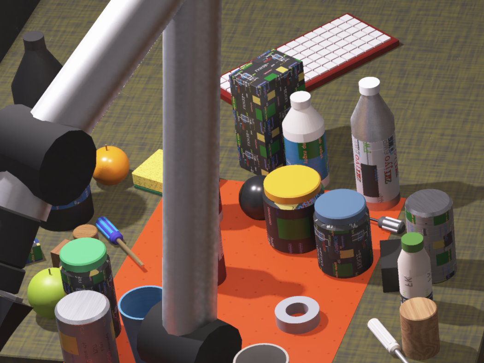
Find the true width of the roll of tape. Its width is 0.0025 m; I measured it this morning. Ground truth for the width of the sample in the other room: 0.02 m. Roughly 0.06 m. The 0.0025 m figure must have the wrong number or unit.
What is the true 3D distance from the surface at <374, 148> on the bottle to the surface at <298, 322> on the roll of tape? My estimate is 0.31 m.
